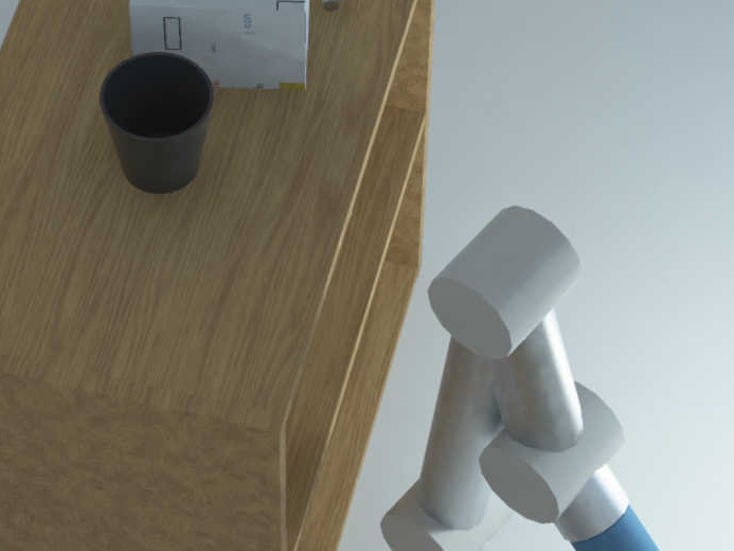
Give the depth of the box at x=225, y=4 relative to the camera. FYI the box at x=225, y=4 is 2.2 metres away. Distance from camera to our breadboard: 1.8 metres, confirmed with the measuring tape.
2.2 metres

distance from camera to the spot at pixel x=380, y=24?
2.3 metres

